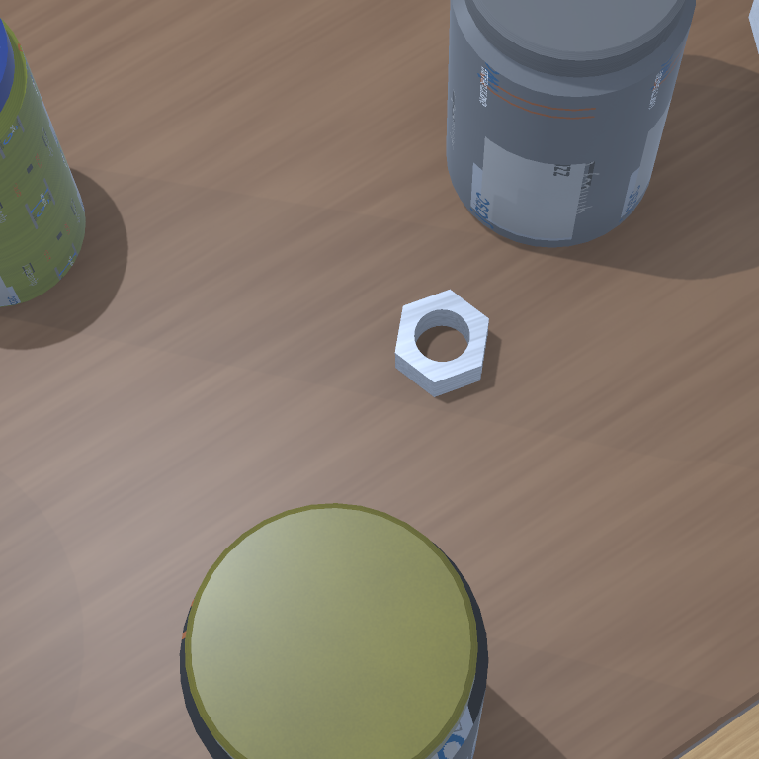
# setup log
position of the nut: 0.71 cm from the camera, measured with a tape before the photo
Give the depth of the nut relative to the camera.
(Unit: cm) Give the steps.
0.71 cm can't be right, so I'll go by the picture.
Actual size ≈ 3.2 cm
Edge pixels: (398, 336), (484, 350)
Size in pixels = √((484 − 398)² + (350 − 336)²) = 87 px
Focal length ≈ 1950 px
Depth = focal length × actual size / size in pixels = 1950 × 3.2 / 87 = 71.7 cm
